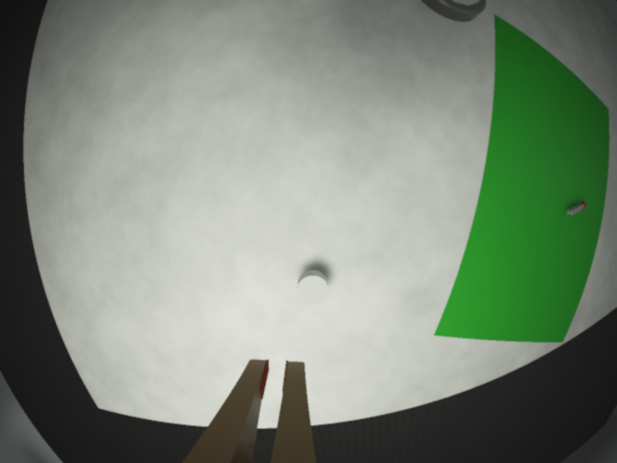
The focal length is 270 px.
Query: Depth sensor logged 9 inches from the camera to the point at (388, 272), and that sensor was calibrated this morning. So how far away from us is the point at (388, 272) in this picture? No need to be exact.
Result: 9 inches, as you mentioned.
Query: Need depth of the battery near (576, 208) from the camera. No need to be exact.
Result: It's 8 inches away.
